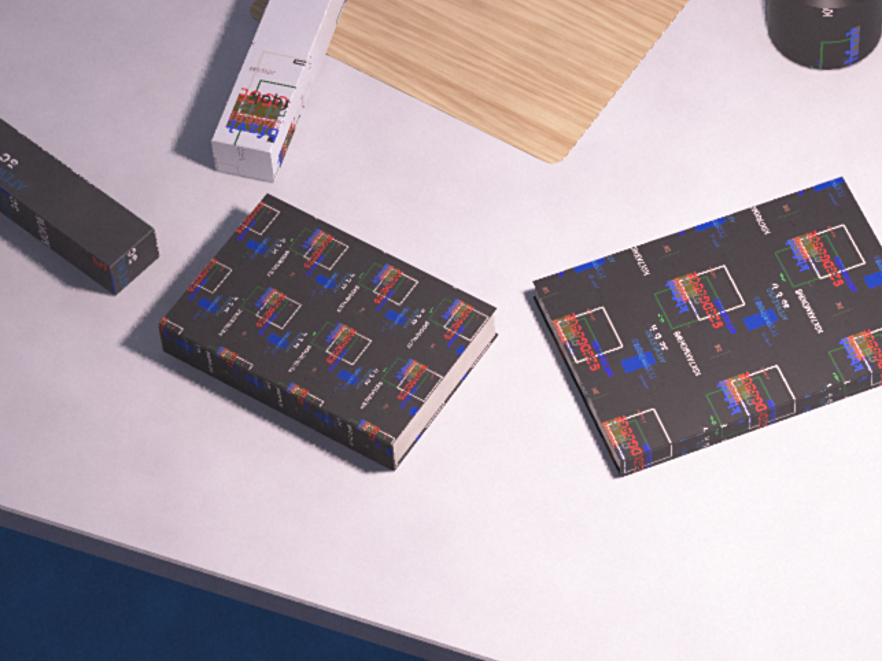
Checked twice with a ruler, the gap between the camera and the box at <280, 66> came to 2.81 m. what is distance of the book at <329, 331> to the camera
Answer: 2.67 m
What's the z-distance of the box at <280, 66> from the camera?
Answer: 2.81 m
